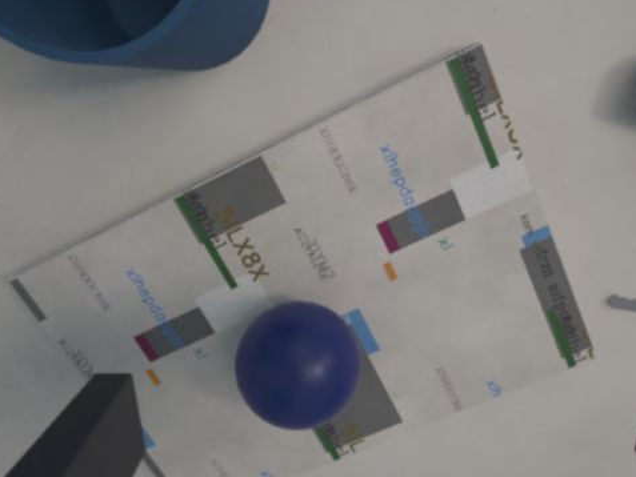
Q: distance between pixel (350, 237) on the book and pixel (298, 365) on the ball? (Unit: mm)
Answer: 68 mm
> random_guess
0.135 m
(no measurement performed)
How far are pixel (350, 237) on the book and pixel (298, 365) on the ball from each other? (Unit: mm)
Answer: 68 mm
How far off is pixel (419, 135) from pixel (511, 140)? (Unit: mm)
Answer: 41 mm
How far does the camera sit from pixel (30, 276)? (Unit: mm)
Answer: 244 mm
